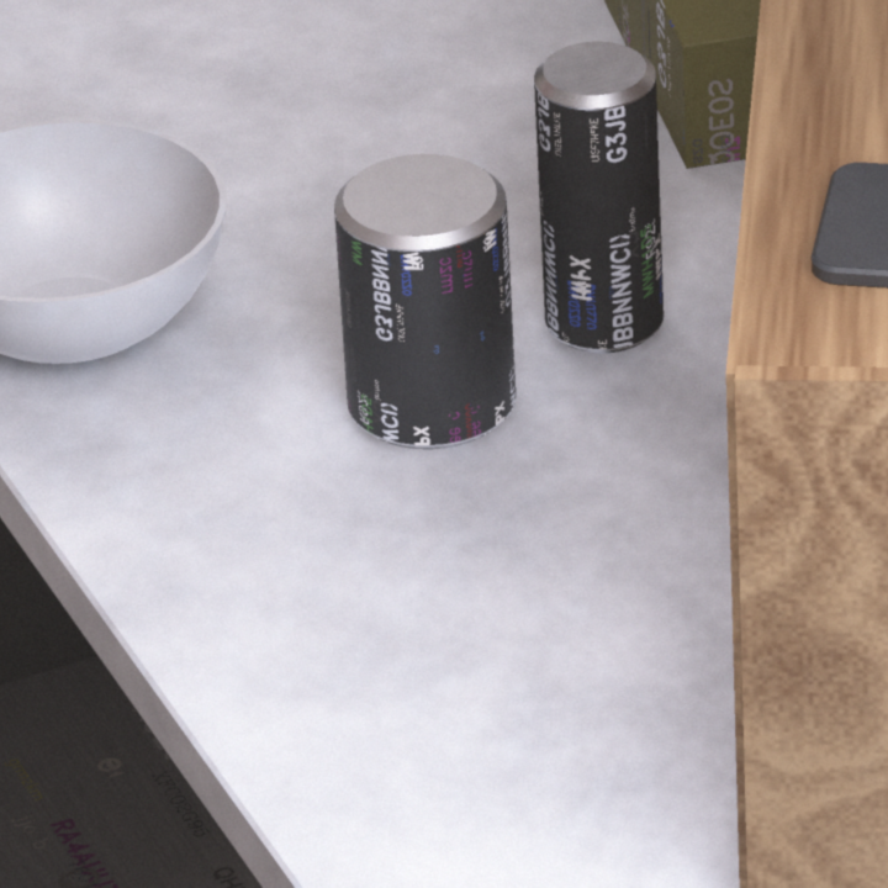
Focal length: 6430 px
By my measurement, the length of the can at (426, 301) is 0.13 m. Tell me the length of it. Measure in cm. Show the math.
Physical size = 13.0 cm (given)
So the length is 13.0 cm.
